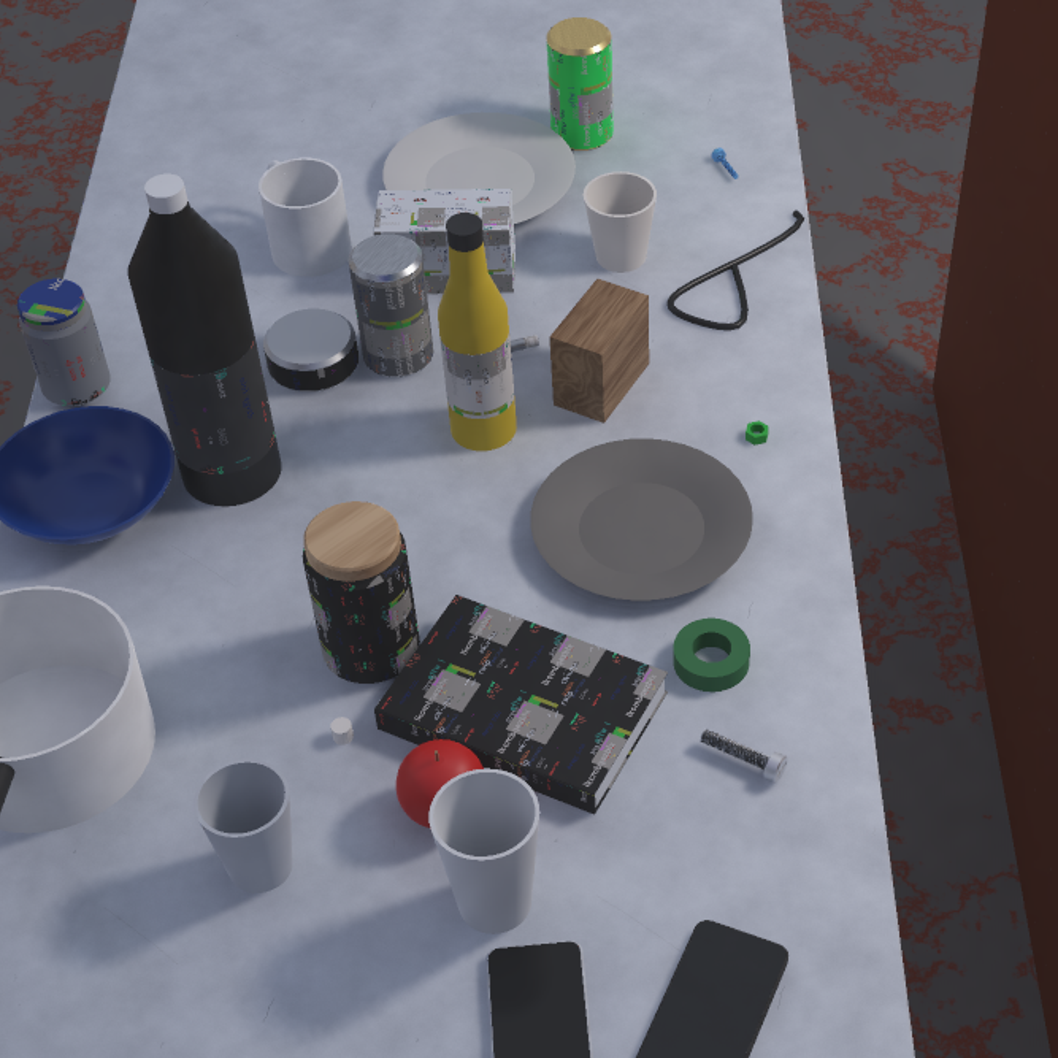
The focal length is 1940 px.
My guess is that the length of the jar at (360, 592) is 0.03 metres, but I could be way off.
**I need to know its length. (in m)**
0.15 metres

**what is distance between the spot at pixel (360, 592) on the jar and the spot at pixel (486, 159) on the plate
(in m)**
0.71 metres

